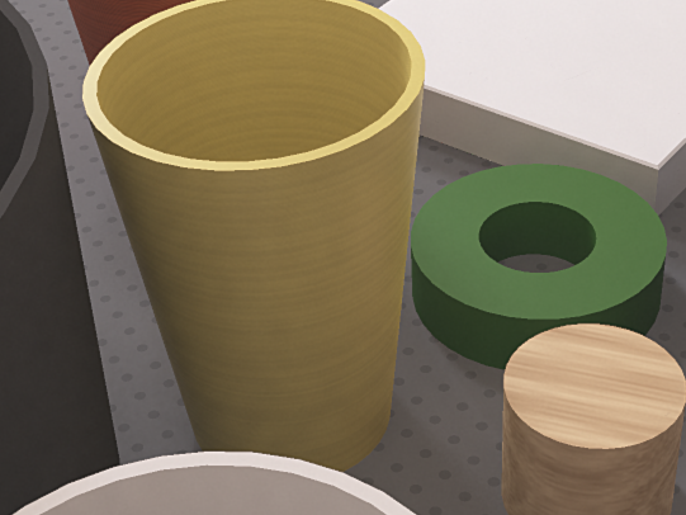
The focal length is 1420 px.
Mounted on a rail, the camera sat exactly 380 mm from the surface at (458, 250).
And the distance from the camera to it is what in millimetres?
380 mm.
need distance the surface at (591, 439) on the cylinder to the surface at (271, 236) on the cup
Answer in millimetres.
About 81 mm.
